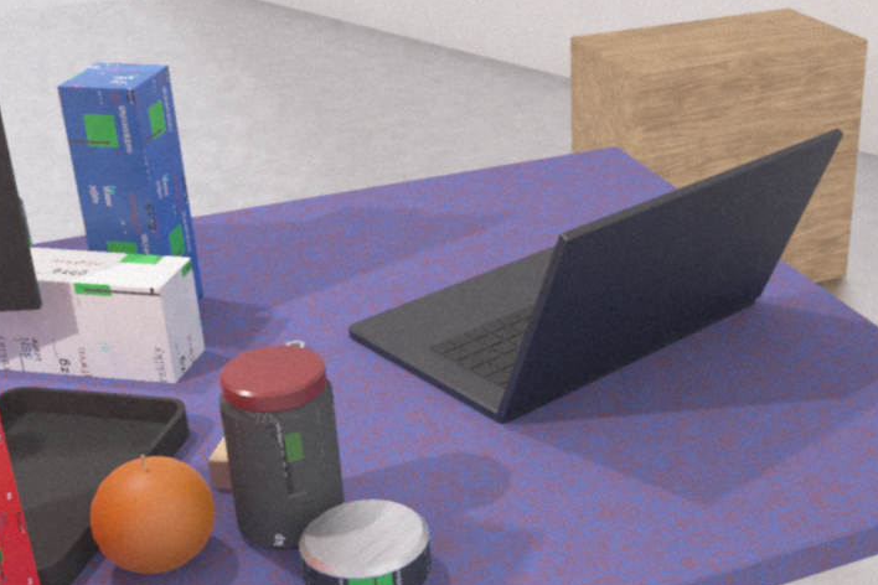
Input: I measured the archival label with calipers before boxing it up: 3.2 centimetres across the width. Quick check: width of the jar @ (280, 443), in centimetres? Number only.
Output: 7.3
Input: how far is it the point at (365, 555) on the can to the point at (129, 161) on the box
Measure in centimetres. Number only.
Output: 47.8
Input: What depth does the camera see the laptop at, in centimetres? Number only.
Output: 103.3
